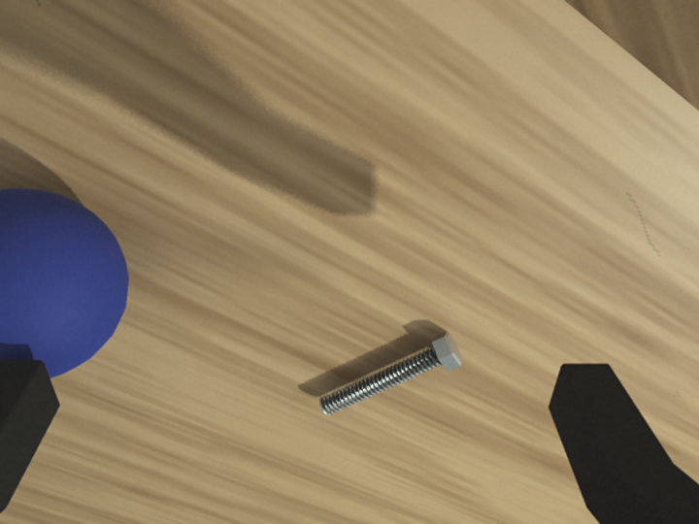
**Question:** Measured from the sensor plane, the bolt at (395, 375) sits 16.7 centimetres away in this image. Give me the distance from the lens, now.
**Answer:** 16.7 centimetres

